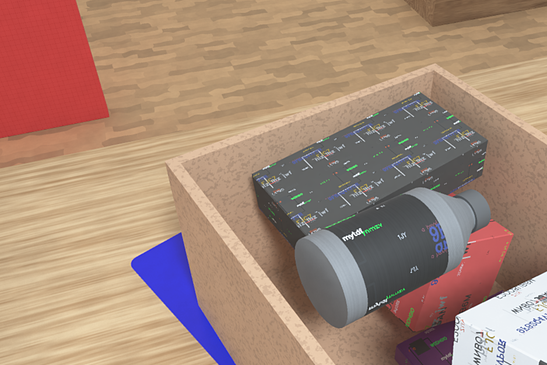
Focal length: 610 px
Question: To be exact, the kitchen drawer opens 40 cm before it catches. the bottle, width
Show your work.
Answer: Depth ≈ 39.5 cm
Endpoints: (375, 205), (417, 288)
Size in the image = √((417 − 375)² + (288 − 205)²) = 93 px
Actual size = depth × size in the image ÷ focal length = 39.5 × 93 ÷ 610 = 6.0 cm
